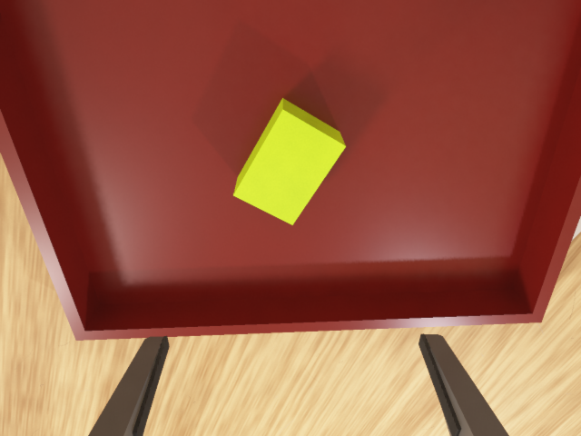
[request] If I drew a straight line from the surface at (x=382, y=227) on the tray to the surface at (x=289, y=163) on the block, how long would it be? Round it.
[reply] 0.08 m
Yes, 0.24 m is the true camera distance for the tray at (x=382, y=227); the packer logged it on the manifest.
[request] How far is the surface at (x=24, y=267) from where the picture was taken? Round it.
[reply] 0.25 m
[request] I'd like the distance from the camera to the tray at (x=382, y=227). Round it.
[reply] 0.24 m
